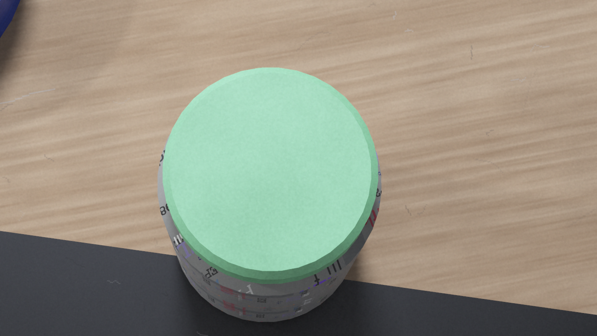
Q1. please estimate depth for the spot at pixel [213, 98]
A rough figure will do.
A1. About 39cm from the camera.

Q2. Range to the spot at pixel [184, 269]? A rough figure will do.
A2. It's about 46cm away.

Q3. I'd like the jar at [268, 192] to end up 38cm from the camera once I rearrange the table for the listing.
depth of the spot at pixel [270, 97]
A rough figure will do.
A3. Roughly 39cm from the viewpoint.

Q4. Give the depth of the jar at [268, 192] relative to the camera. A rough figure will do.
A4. About 39cm.

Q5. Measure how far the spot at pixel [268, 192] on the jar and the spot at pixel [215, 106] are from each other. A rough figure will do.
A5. I'd say 3cm.

